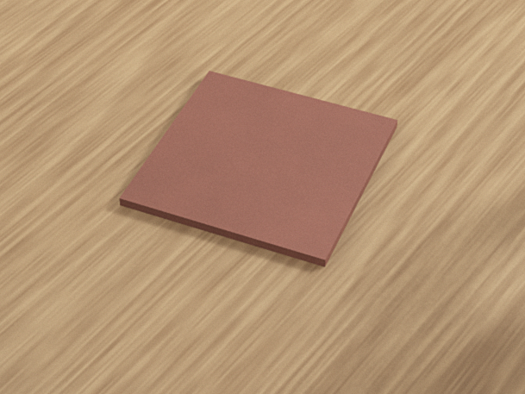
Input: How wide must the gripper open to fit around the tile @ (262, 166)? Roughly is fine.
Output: The tile @ (262, 166) measures 6 cm across.
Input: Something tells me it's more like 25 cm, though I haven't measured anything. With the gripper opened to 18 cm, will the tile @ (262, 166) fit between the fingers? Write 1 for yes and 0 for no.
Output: 1
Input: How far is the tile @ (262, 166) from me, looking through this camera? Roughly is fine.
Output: Along the camera's viewing axis, the tile @ (262, 166) is 34 cm out.
